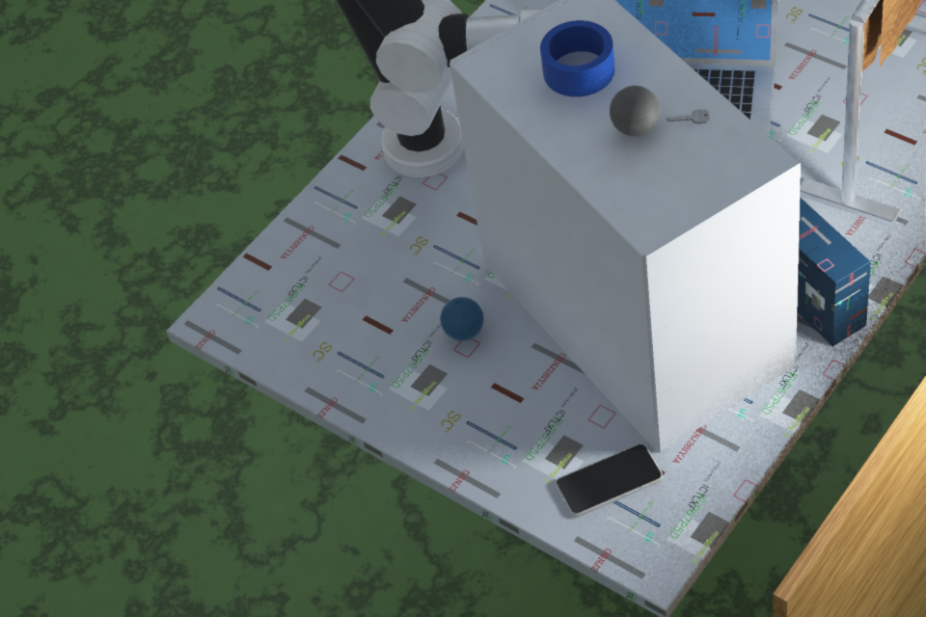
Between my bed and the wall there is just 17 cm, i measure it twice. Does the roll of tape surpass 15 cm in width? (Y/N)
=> N
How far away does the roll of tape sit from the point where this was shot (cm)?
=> 261
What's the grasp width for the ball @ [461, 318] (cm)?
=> 7
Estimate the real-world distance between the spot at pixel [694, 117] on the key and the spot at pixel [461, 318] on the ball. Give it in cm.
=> 53
